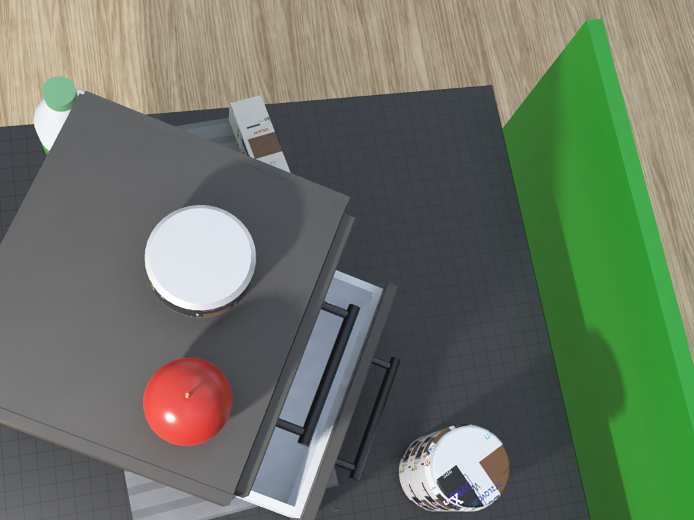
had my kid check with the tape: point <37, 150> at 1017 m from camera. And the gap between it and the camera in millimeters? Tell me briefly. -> Roughly 1017 mm. The 1017 m figure must have the wrong number or unit.
